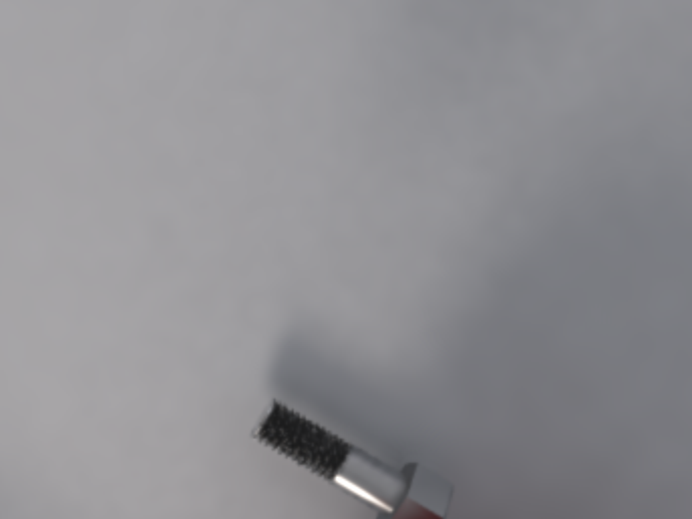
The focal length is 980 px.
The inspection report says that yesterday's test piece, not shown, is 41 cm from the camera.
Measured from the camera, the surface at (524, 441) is 13 cm away.
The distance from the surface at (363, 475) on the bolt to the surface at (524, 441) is 2 cm.
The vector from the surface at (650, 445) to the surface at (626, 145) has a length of 4 cm.
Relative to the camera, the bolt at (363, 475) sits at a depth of 12 cm.
